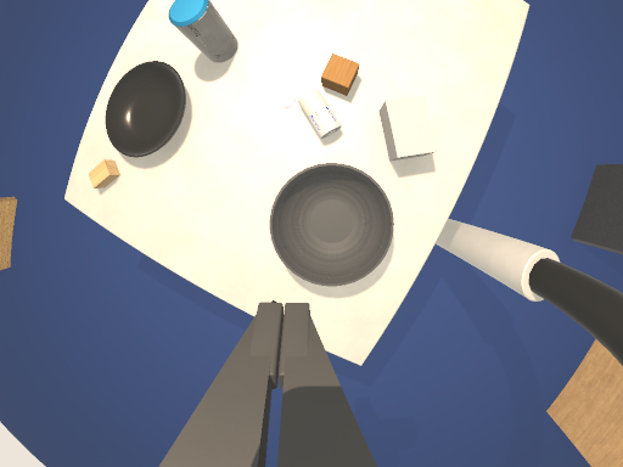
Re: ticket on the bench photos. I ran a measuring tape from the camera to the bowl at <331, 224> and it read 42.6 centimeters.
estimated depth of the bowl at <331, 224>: 42.6 centimeters
